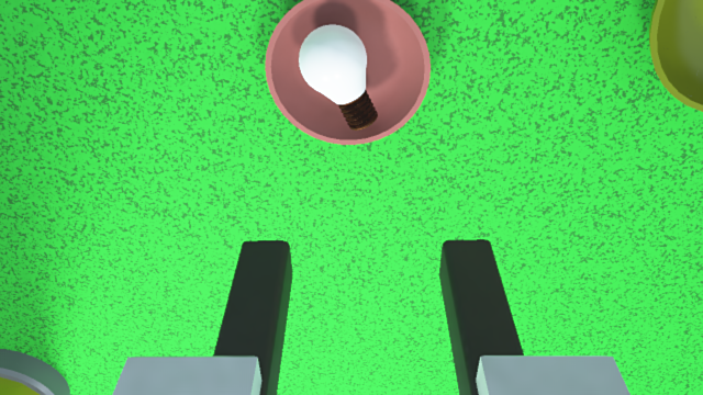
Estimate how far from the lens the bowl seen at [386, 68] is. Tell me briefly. Maybe 11.6 inches.
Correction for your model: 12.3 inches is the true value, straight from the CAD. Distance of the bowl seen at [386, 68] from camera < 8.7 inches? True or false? false
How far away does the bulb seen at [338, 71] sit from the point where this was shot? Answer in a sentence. It's 10.8 inches away.
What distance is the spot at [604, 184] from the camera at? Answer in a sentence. The depth is 14.2 inches.
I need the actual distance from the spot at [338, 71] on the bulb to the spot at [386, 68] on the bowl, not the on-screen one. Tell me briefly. 1.9 inches
